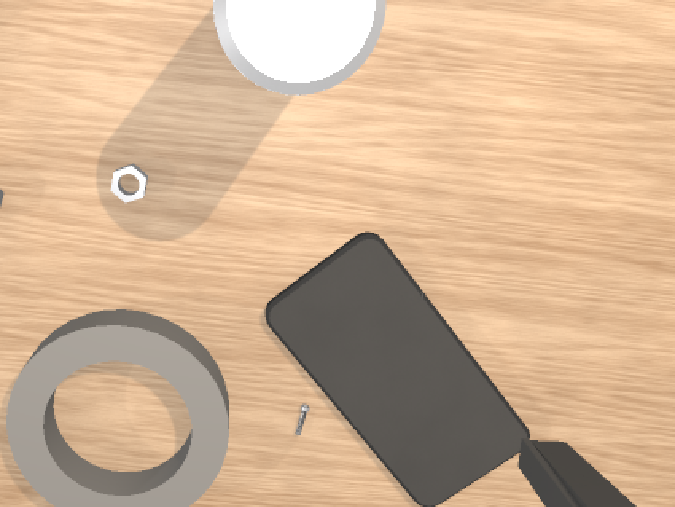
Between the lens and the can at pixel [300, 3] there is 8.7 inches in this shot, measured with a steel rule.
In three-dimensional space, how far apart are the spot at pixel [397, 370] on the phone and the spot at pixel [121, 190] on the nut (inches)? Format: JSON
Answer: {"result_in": 5.9}
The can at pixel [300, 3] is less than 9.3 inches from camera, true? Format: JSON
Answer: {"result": true}
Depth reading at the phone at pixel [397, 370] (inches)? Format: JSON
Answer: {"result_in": 14.8}
